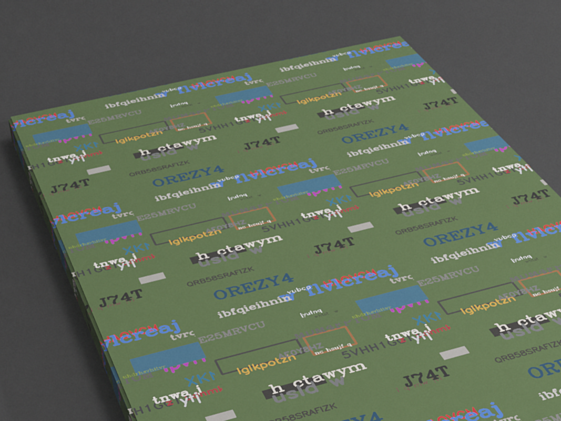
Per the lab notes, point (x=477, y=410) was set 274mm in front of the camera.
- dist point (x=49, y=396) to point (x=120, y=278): 34mm
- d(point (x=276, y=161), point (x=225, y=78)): 47mm
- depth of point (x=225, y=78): 393mm
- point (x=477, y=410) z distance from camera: 274mm
